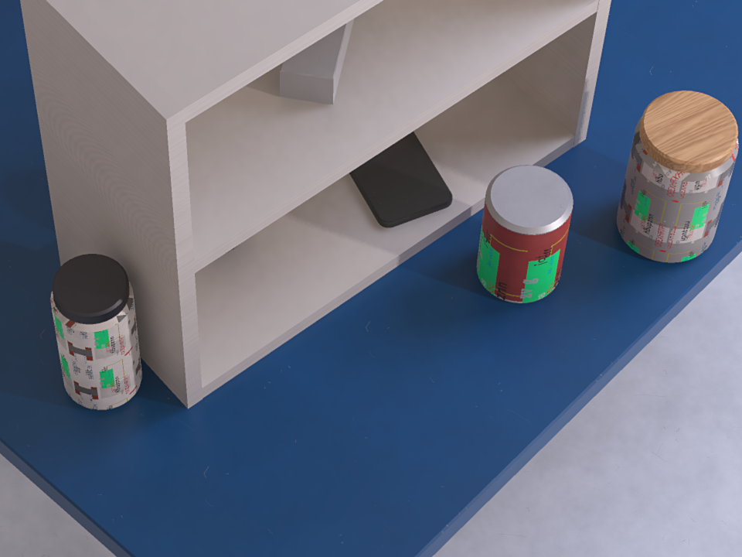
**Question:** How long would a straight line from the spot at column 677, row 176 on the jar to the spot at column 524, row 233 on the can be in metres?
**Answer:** About 0.14 metres

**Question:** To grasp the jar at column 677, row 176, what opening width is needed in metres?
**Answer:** About 0.09 metres

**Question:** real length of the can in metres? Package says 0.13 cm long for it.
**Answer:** I think there's been a mix-up: it looks like 0.13 metres, not 0.13 cm.

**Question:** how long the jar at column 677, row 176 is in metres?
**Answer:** About 0.16 metres

